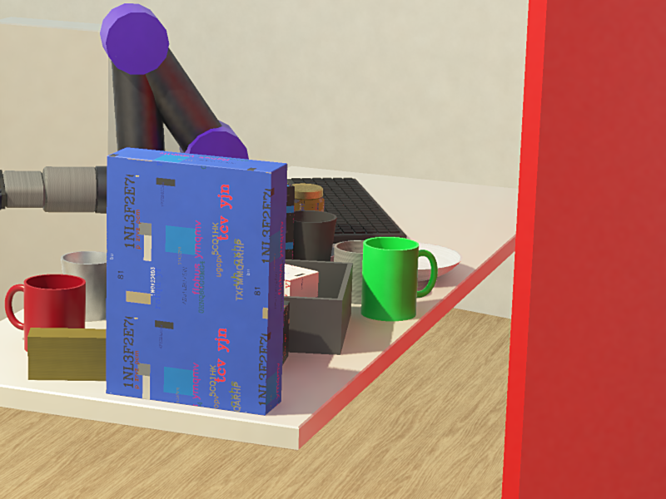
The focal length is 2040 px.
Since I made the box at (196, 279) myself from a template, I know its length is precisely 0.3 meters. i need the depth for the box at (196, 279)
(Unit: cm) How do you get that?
True size = 30.0 cm (given)
Edges: (190, 405), (197, 154)
Size in pixels = √((197 − 190)² + (405 − 154)²) = 251 px
Distance from the camera = focal length × true size / size in pixels = 2040 × 30.0 / 251 = 243.8 cm
